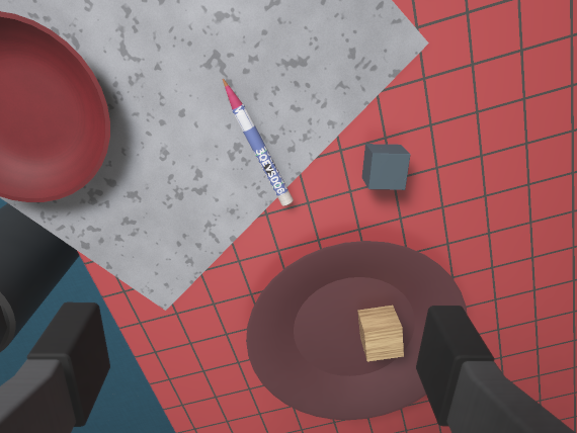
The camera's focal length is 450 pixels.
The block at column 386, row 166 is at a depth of 0.309 metres.
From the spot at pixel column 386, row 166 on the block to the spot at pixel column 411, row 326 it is 0.158 metres.
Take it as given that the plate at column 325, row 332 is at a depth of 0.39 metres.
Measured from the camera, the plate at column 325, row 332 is 0.39 metres away.
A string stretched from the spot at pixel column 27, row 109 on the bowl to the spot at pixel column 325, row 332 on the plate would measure 0.283 metres.
